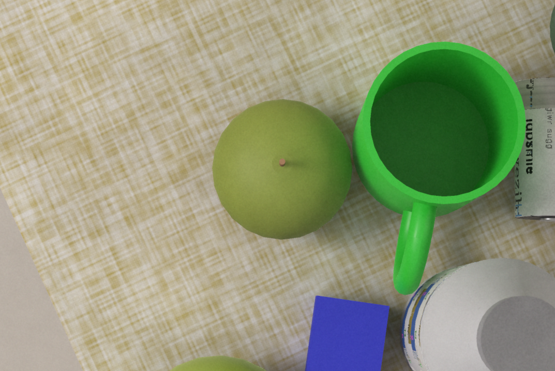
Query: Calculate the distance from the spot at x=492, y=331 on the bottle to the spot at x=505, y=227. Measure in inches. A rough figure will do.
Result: Roughly 8 in in a straight line.
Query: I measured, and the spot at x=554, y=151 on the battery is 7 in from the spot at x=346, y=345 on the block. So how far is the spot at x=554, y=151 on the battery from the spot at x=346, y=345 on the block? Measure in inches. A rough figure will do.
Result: Based on your figure, 7 in.
